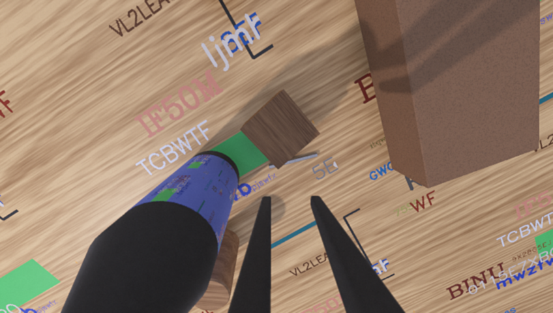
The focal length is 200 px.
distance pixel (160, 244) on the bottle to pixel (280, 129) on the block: 10.5 cm.
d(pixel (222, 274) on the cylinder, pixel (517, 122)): 26.4 cm.
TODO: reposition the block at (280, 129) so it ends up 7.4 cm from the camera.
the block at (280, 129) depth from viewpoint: 15.5 cm.
